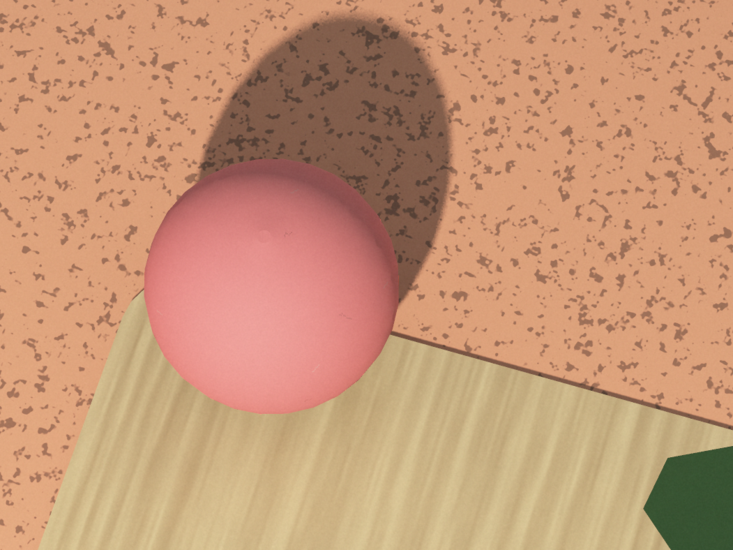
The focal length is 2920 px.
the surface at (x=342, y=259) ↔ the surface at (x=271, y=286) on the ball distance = 1.7 centimetres.
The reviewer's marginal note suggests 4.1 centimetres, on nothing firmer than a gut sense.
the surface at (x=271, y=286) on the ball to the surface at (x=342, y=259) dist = 1.7 centimetres.
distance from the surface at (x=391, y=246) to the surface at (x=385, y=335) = 2 centimetres.
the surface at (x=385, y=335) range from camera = 64.3 centimetres.
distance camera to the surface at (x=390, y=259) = 64.1 centimetres.
